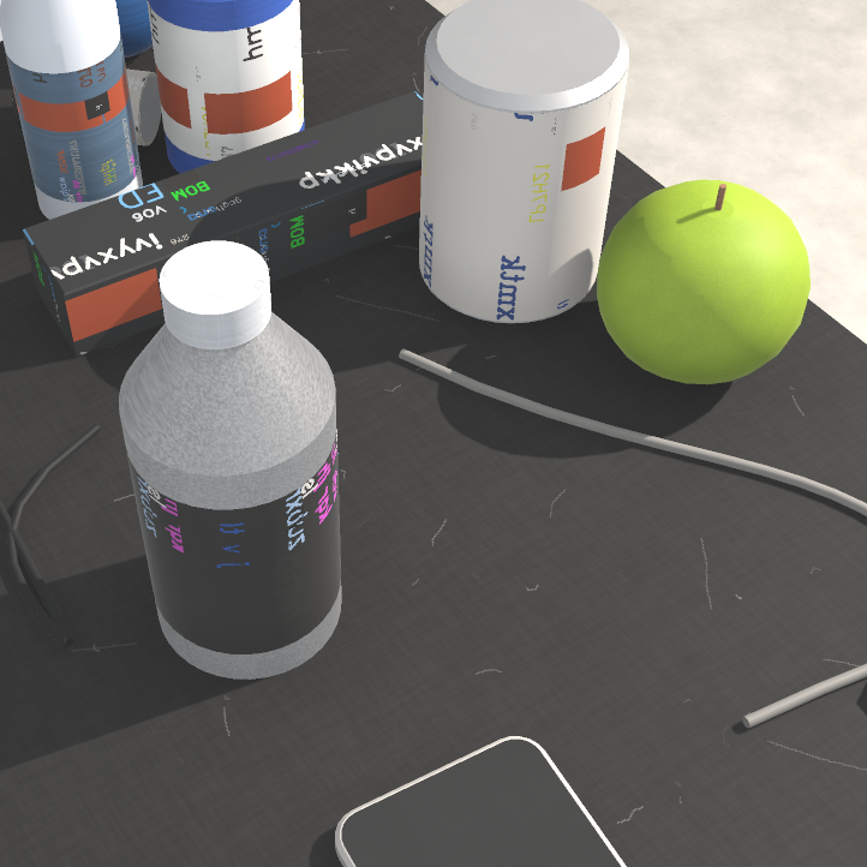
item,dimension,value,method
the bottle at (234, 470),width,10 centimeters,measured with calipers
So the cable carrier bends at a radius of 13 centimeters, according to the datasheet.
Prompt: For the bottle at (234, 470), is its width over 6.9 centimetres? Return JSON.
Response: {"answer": true}

